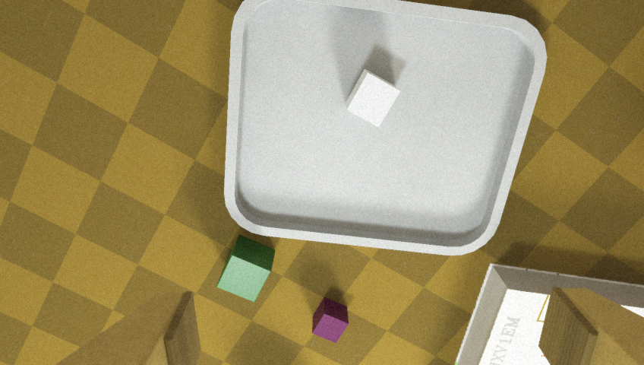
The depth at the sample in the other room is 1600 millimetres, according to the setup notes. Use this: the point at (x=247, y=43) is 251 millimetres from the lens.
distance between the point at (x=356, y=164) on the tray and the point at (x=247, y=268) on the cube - 97 millimetres
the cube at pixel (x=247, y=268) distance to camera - 277 millimetres
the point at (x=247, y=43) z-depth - 251 millimetres
